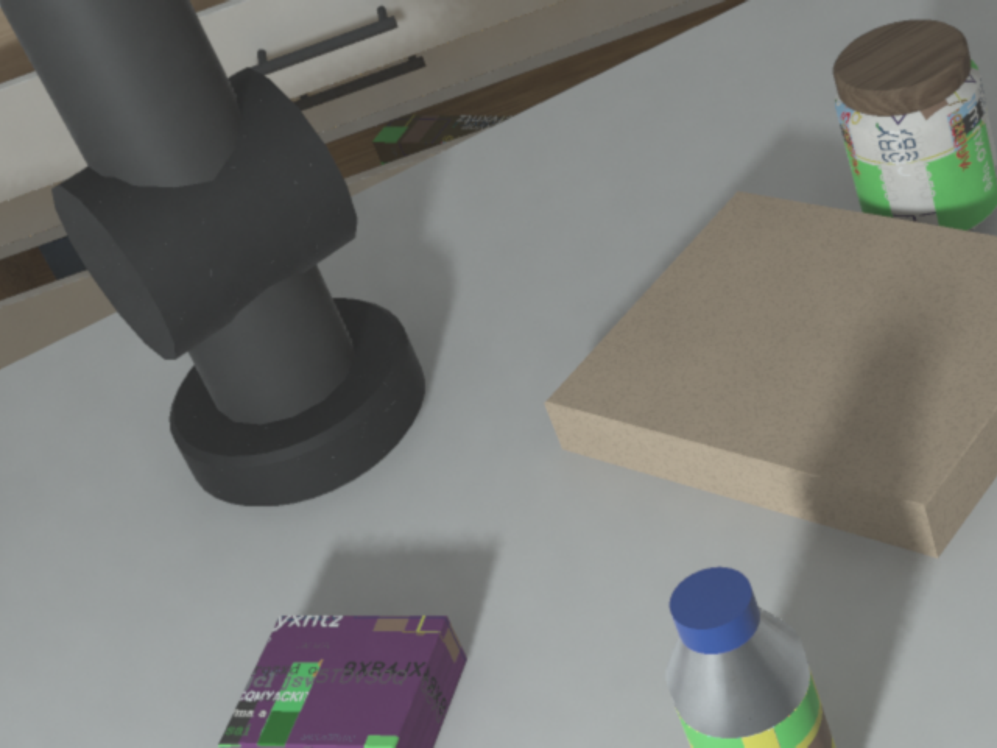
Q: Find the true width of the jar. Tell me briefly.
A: Edge to edge, the jar spans 0.07 m.
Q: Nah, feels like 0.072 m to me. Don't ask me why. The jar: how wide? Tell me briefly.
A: The jar measures 0.07 m across.
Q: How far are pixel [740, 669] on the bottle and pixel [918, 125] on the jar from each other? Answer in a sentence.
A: In the real scene, pixel [740, 669] on the bottle and pixel [918, 125] on the jar are separated by 0.356 m, point to point.
